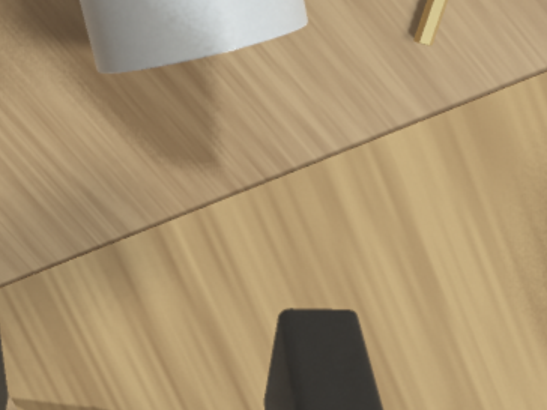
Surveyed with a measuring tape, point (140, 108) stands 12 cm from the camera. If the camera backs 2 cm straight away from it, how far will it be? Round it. 14 cm
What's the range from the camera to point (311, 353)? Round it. About 9 cm
